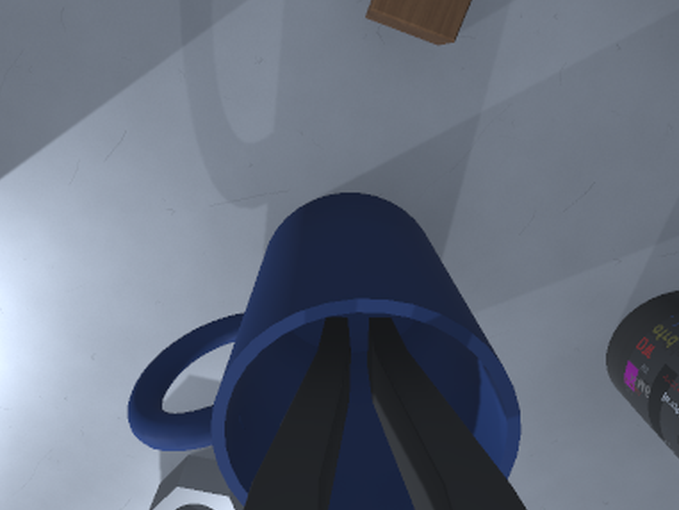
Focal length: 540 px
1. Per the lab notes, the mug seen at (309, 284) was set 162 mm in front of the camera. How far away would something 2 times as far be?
324 mm.
